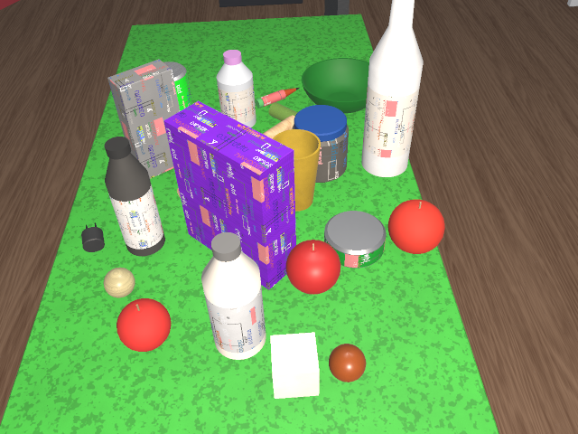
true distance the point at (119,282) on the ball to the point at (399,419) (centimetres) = 38
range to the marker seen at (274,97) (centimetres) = 106
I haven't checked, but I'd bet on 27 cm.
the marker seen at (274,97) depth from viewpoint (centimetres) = 106
